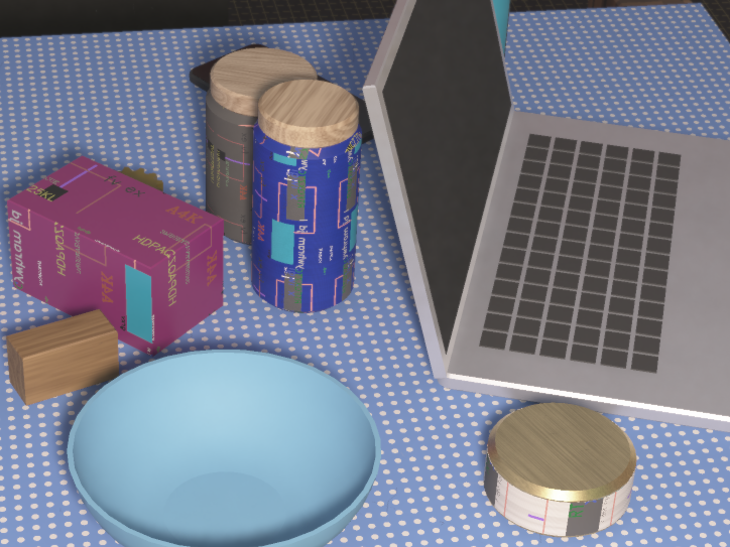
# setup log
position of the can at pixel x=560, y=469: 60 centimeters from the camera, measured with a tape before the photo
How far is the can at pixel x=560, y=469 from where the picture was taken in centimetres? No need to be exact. 60 centimeters
